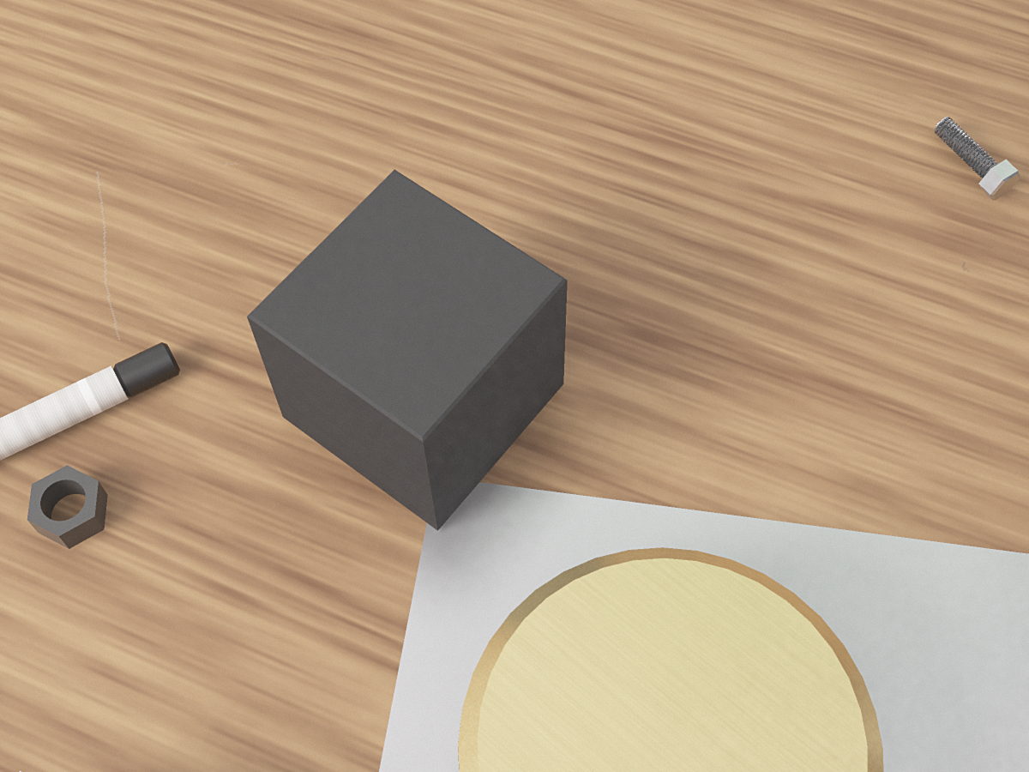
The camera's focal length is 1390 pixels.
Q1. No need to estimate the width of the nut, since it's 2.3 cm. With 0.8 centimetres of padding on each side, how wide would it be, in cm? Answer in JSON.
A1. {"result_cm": 3.9}

